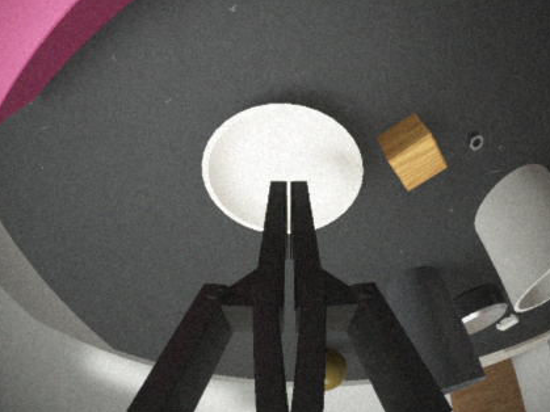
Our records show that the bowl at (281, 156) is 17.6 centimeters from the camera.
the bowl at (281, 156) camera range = 17.6 centimeters
